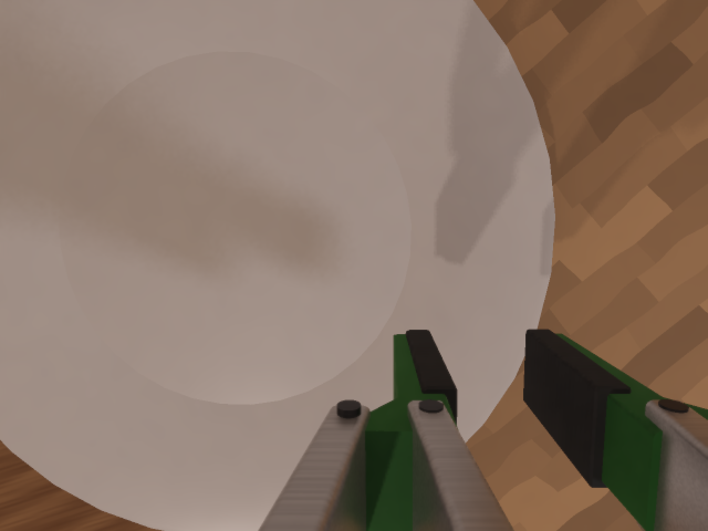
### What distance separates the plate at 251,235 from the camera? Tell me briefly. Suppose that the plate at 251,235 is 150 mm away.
That's 150 mm.

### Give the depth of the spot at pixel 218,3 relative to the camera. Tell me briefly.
That's 138 mm.

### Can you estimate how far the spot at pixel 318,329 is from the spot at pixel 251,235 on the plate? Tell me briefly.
Straight line: 38 mm.

